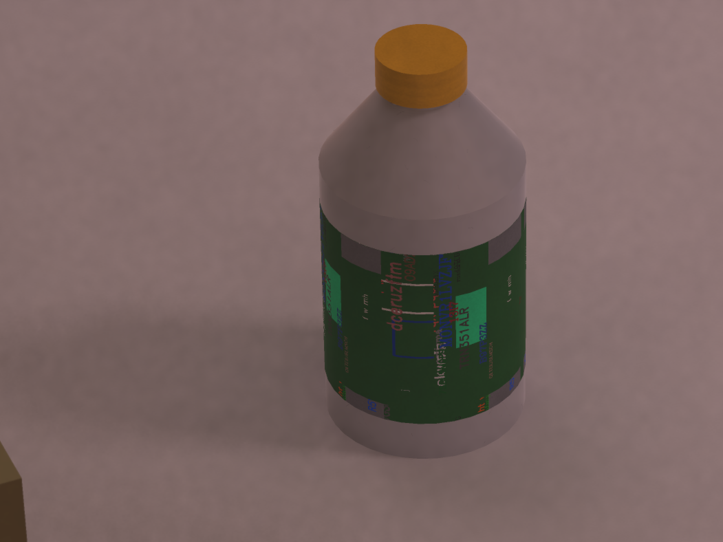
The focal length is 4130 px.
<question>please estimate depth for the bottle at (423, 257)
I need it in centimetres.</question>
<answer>The bottle at (423, 257) sits about 134.1 cm away.</answer>
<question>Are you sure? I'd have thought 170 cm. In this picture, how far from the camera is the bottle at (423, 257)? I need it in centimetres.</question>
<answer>Depth: 134.1 cm.</answer>
